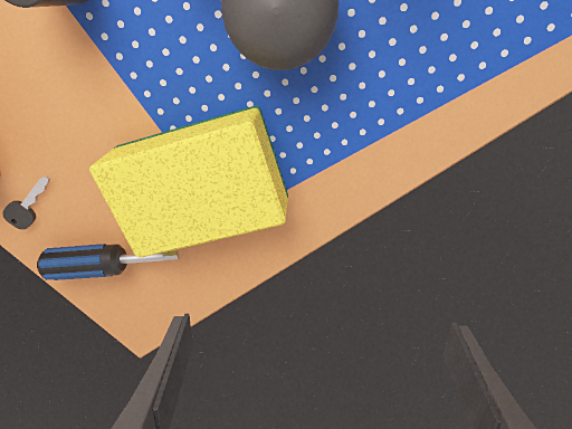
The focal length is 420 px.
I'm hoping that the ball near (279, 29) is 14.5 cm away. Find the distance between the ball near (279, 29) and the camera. 18.4 cm.
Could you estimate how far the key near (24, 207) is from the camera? Maybe 29.4 cm.
